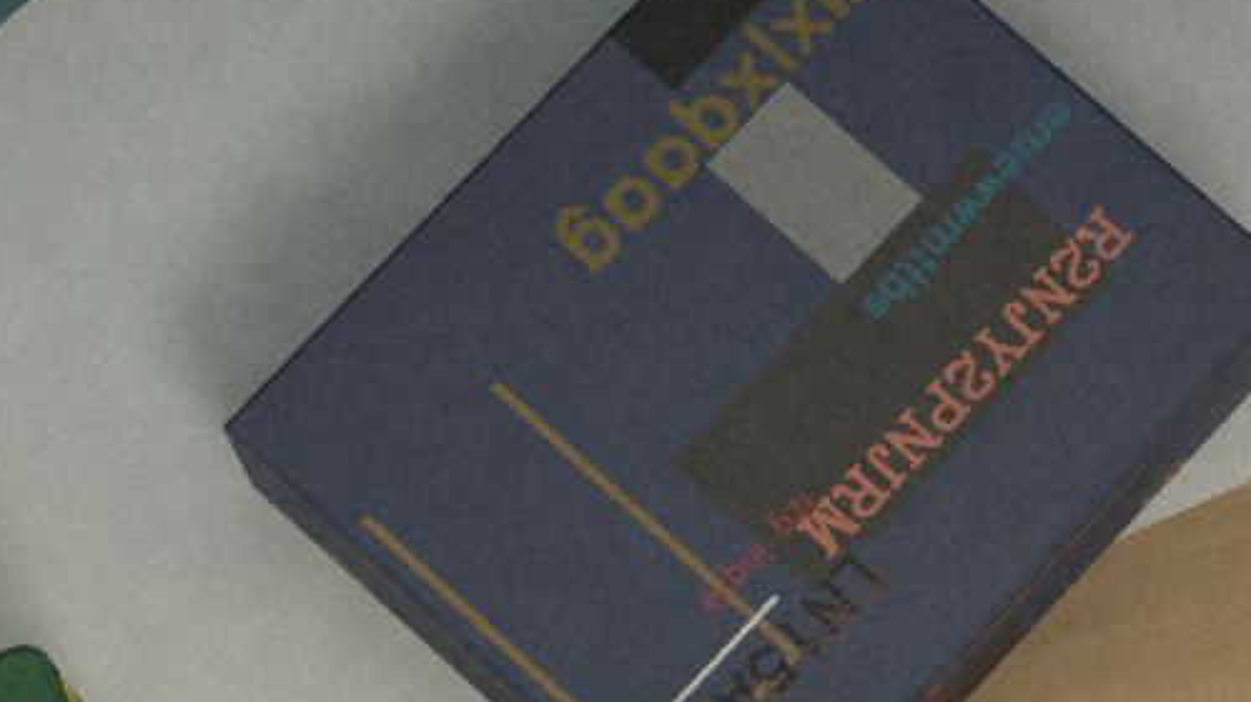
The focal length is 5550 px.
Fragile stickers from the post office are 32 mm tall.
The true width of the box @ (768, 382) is 86 mm.
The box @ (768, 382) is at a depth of 557 mm.
